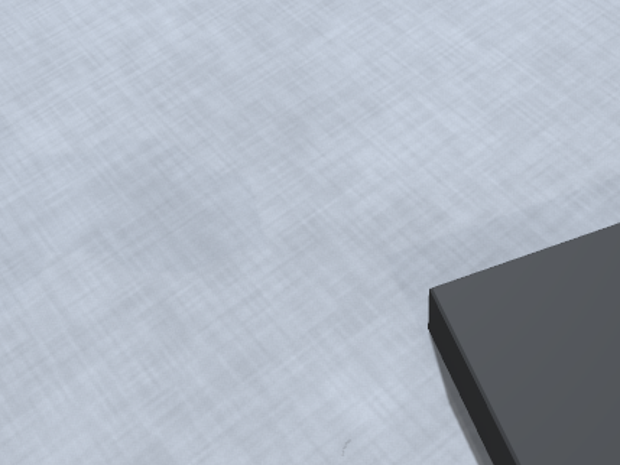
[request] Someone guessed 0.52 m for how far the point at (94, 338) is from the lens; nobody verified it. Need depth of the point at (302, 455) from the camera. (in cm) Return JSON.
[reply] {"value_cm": 25.5}
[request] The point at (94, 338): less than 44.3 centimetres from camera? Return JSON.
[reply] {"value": true}
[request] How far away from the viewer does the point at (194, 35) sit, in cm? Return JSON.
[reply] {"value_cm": 36.5}
